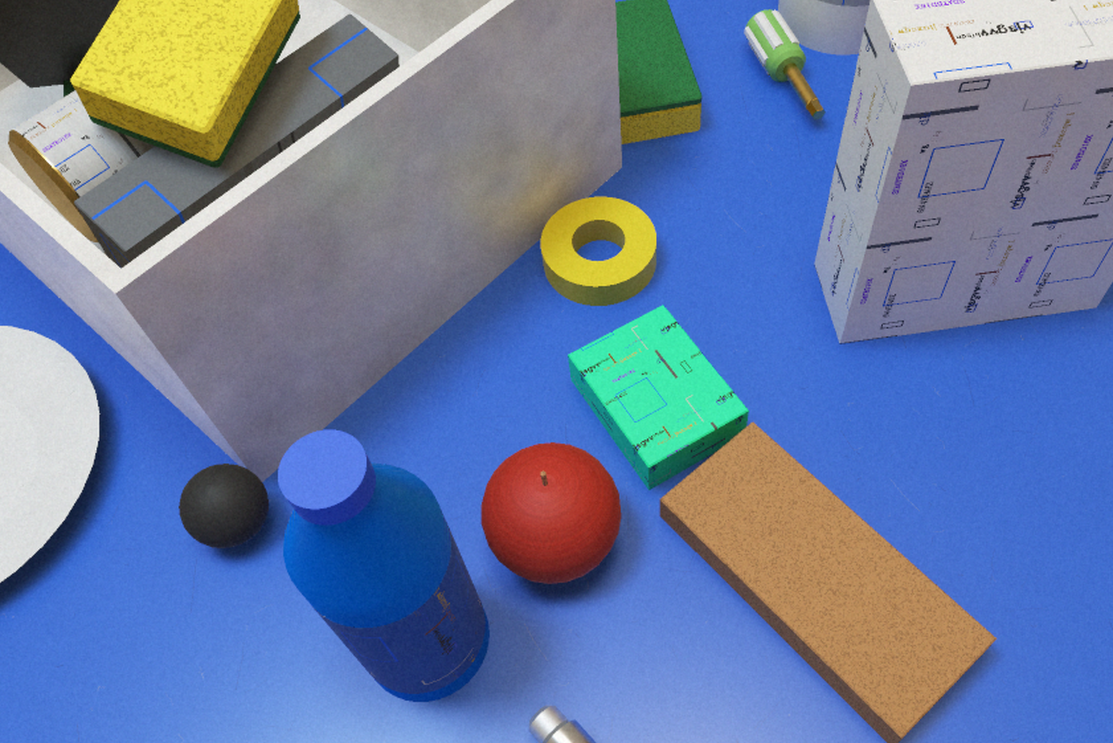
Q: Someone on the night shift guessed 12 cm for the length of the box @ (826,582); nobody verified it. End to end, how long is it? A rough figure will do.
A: Approximately 15 cm.
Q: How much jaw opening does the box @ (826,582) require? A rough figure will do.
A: Approximately 7 cm.
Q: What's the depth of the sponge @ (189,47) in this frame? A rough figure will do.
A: Approximately 51 cm.
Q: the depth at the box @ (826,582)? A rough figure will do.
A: Approximately 48 cm.
